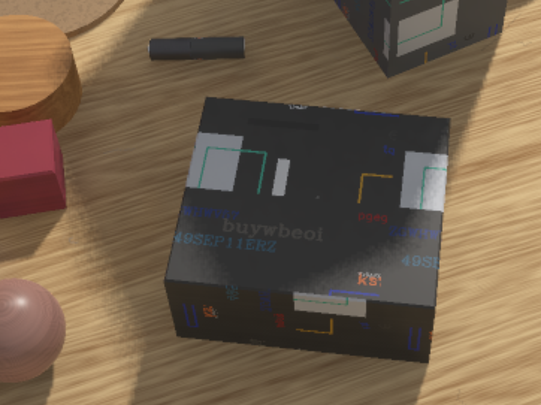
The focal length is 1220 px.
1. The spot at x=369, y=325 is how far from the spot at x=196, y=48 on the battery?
The vector from the spot at x=196, y=48 on the battery to the spot at x=369, y=325 has a length of 17.3 centimeters.
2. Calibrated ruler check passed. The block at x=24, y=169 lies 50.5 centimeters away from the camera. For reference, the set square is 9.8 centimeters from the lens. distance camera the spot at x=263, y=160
Seen from the camera, the spot at x=263, y=160 lies at a depth of 48 centimeters.
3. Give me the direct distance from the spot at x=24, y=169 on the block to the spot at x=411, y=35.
A straight line from the spot at x=24, y=169 on the block to the spot at x=411, y=35 would be 17.9 centimeters long.
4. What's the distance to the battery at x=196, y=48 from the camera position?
In camera coordinates, the battery at x=196, y=48 has a depth of 56.2 centimeters.
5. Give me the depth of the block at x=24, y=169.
The block at x=24, y=169 is at a depth of 50.5 centimeters.
